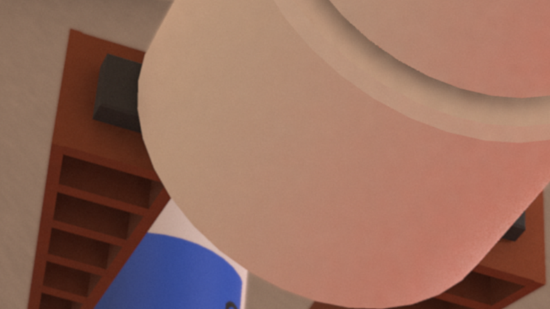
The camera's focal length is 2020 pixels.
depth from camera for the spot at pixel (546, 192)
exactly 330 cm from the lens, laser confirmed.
330 cm
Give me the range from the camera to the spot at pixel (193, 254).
51.8 cm
